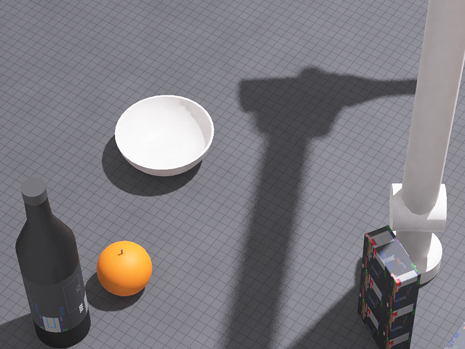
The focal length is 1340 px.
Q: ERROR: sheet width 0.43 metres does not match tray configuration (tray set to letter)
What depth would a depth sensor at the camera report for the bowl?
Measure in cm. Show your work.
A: Real span ≈ 14.6 cm
Edges: (115, 135), (213, 135)
Span in pixels = 213 - 115 = 98 px
Depth = focal length · real span / span in pixels = 1340 · 14.6 / 98 = 199.6 cm
